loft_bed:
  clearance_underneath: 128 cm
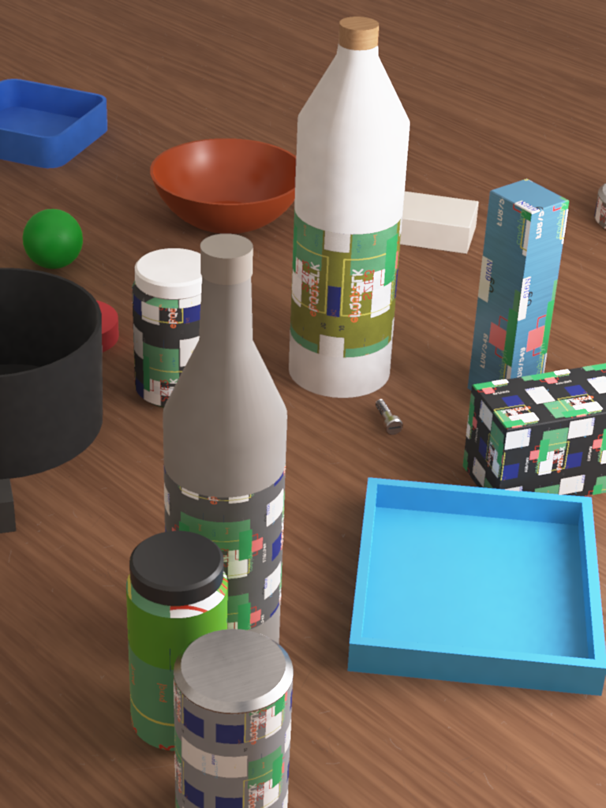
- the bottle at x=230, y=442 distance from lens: 90 cm.
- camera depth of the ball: 142 cm.
